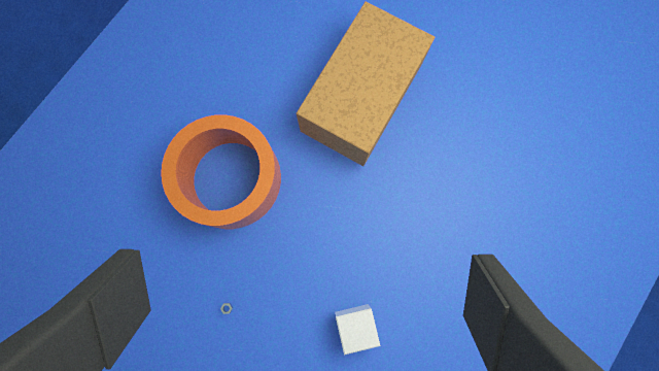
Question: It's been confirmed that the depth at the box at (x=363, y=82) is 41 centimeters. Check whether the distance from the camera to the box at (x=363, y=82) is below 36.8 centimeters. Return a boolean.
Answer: false

